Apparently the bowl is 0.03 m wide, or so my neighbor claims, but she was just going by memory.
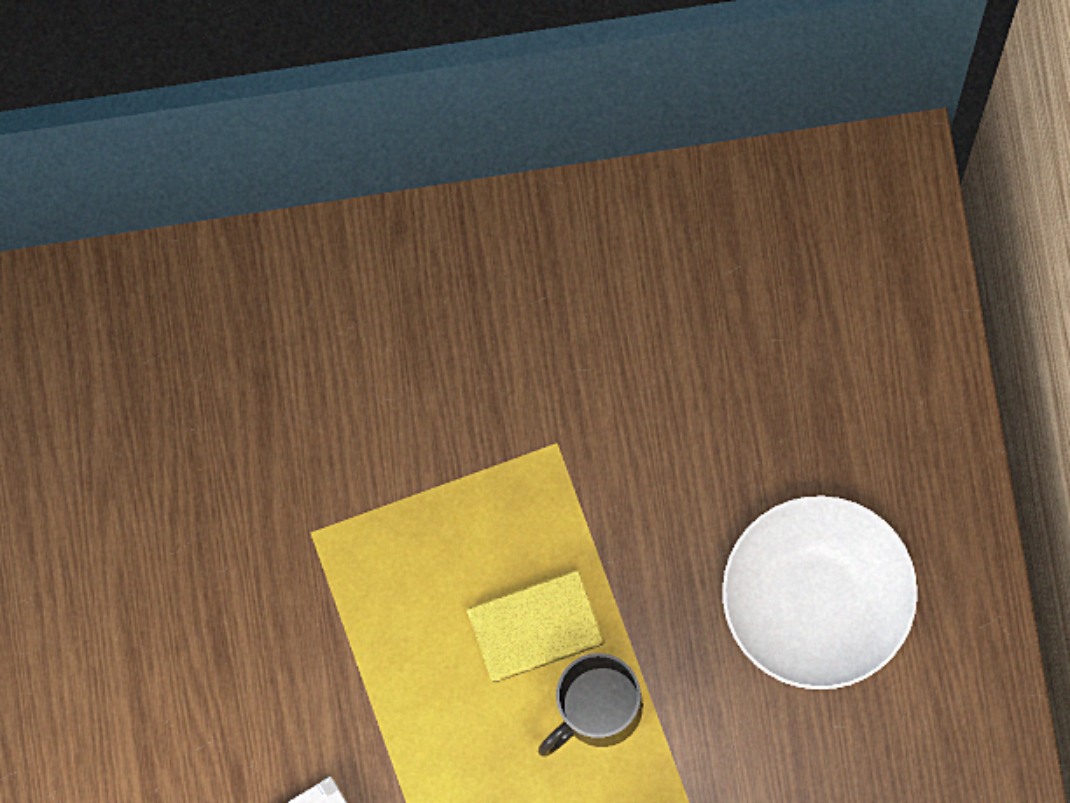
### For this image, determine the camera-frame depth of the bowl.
I'd say 3.04 m.

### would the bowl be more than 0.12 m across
yes

